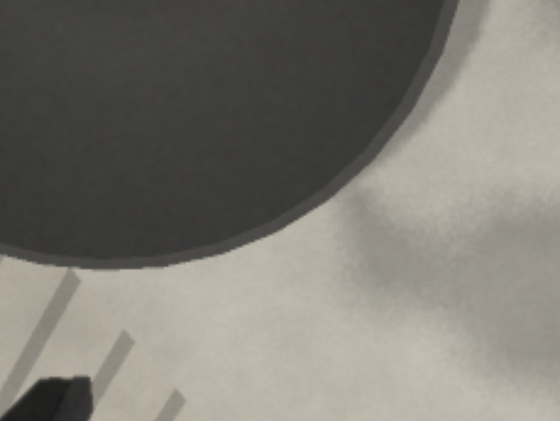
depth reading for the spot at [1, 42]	27 cm
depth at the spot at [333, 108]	24.5 cm
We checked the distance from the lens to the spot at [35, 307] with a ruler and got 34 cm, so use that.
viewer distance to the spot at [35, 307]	34 cm
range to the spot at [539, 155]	29.6 cm
